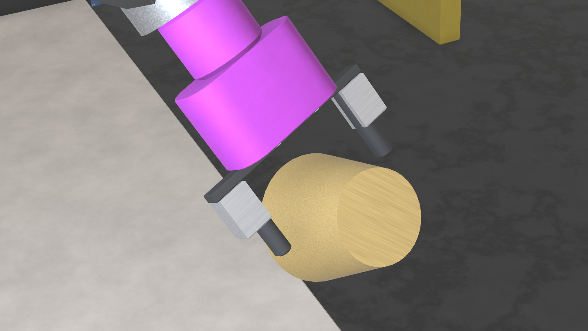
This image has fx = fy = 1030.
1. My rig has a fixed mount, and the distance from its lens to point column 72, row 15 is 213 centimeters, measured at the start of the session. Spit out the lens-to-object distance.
213 centimeters.
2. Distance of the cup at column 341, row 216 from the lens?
That's 74 centimeters.
